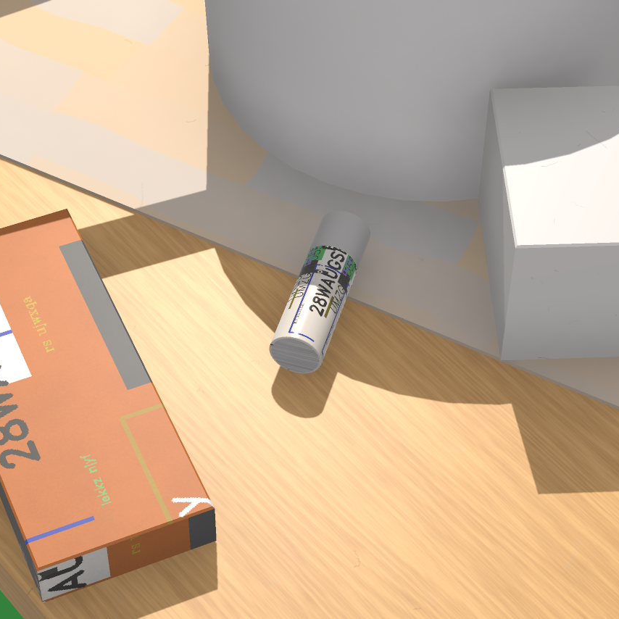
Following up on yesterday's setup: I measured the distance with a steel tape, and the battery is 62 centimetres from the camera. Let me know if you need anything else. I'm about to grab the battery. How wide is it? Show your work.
Depth ~ 62.0 cm (given)
Endpoints: (296, 282), (344, 301)
Span in pixels = sqrt((344 - 296)**2 + (301 - 282)**2) = 52 px
Focal length ~ 1880 px
Physical span = depth * span in pixels / focal length = 62.0 * 52 / 1880 = 1.7 cm
